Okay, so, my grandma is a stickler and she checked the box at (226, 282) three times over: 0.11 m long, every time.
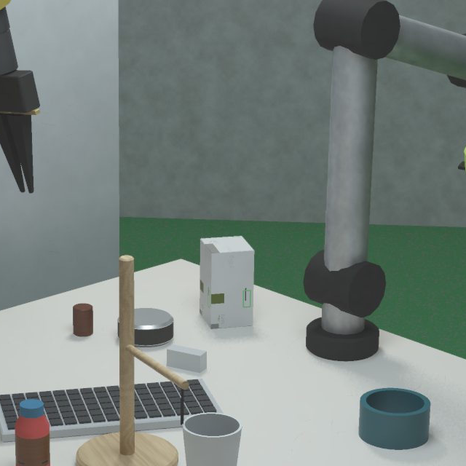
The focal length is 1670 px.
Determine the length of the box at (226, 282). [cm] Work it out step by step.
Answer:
True span ~ 11.0 cm (your figure)
No estimate is needed, so the answer is 11.0 cm.
